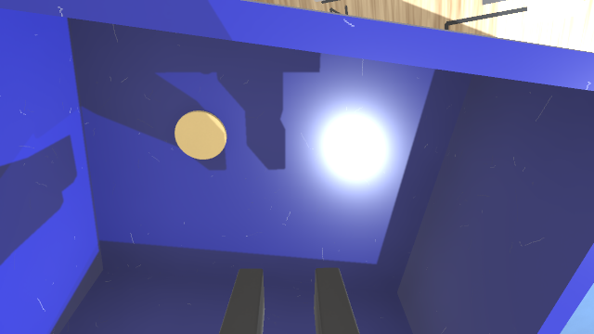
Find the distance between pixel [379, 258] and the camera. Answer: I'd estimate 18.4 cm.
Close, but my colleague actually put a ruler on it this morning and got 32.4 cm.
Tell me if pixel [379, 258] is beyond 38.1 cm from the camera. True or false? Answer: false
